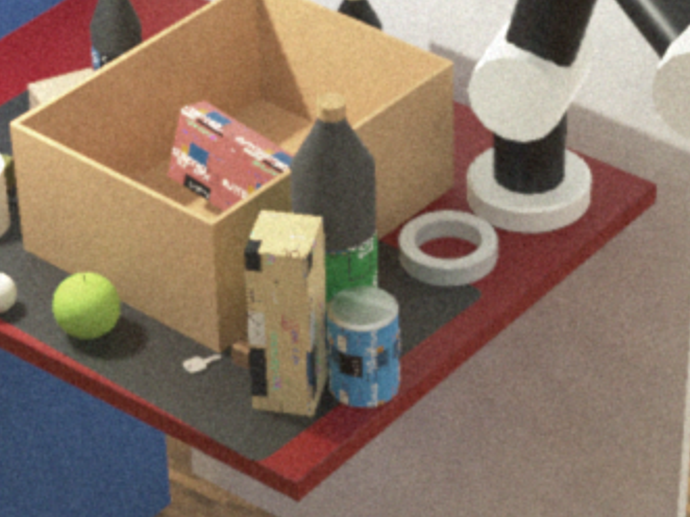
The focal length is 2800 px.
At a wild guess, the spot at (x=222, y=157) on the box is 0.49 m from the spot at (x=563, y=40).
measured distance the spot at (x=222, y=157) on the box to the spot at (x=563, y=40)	0.4 m
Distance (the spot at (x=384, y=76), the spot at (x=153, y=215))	0.4 m
